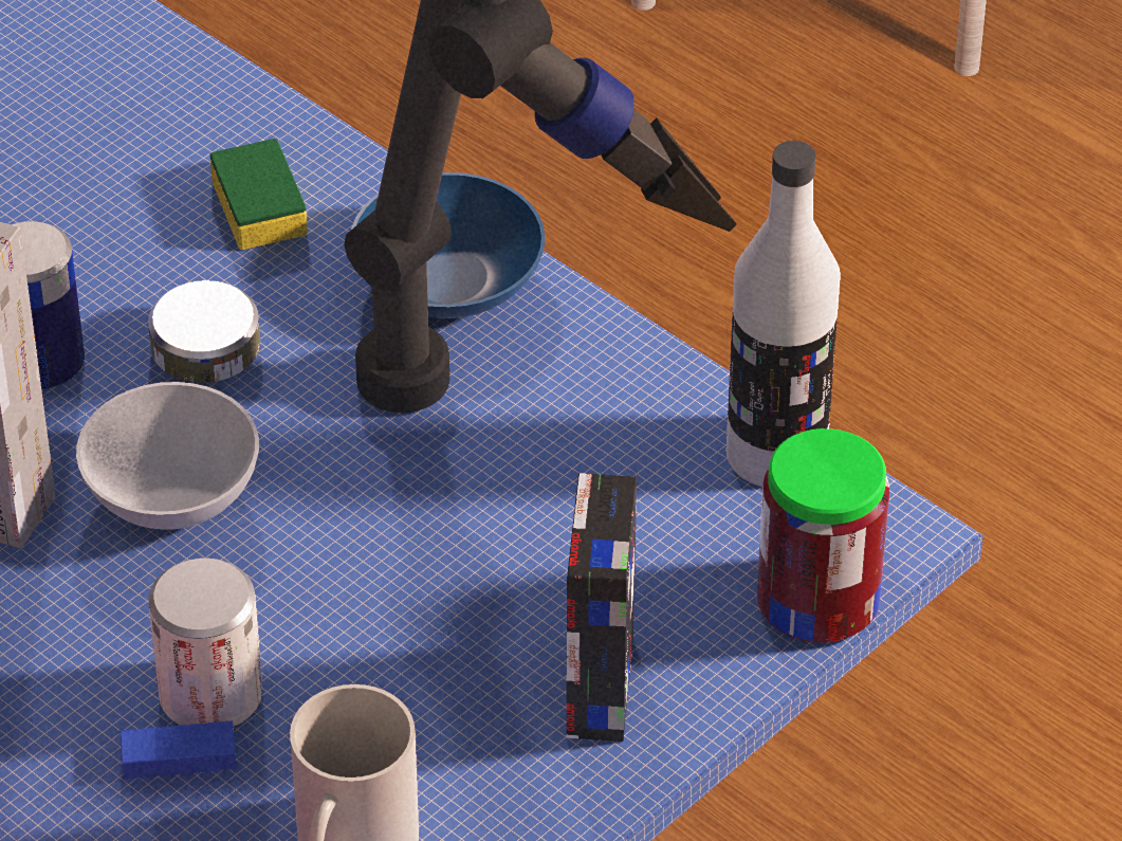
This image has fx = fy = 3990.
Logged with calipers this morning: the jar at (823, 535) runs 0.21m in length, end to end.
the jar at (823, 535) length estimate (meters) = 0.21
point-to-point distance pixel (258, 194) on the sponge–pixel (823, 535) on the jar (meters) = 0.83
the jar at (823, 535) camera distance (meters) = 3.72
